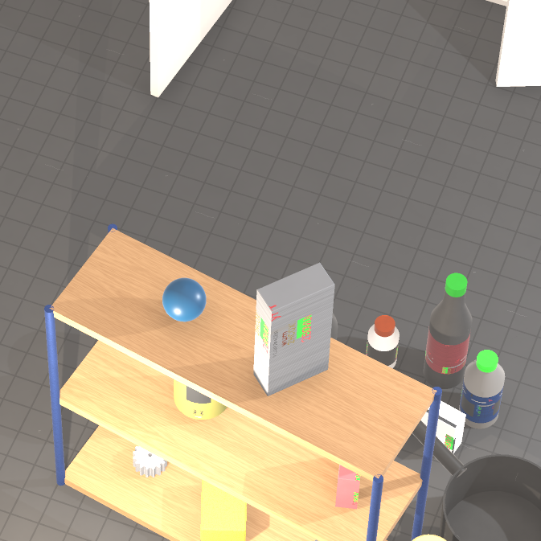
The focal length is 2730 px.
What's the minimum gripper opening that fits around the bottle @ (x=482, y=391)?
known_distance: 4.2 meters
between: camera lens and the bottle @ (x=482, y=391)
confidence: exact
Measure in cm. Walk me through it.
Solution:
Depth = 420.0 cm (from the question)
Edge pixels: (462, 385), (502, 392)
Size in the image = sqrt((502 - 462)**2 + (392 - 385)**2) = 41 px
Real size = depth * size in the image / focal length = 420.0 * 41 / 2730 = 6.3 cm
